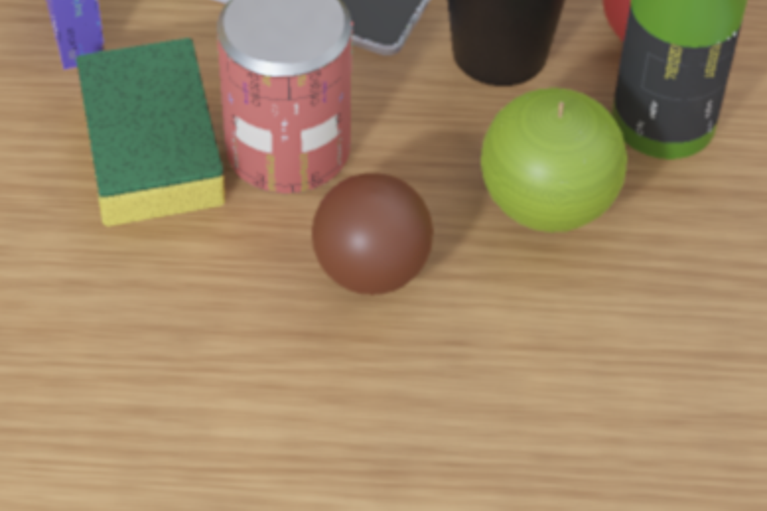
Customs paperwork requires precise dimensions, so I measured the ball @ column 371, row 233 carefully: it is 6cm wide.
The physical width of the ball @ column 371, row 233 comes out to 6cm.
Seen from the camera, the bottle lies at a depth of 88cm.
